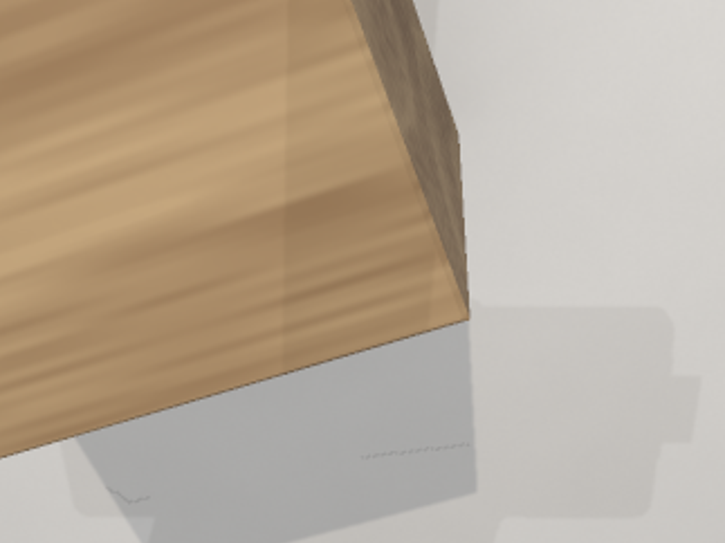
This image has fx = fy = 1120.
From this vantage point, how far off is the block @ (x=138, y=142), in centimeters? 11.2 centimetres
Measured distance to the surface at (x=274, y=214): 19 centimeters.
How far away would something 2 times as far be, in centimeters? 38 centimetres
